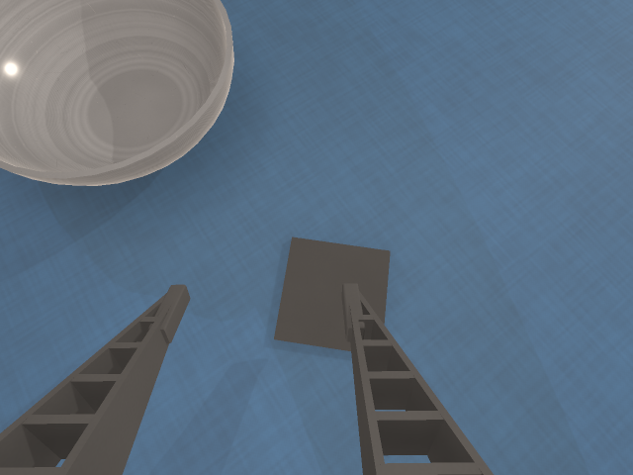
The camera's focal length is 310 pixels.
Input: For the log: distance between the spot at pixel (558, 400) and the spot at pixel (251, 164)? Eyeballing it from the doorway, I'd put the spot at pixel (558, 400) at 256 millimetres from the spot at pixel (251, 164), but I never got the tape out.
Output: ~203 millimetres.
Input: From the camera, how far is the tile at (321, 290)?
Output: ~165 millimetres.
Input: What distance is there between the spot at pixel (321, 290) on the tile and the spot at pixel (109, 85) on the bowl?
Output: ~187 millimetres.
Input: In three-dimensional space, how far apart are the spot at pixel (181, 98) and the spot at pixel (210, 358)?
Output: ~157 millimetres.
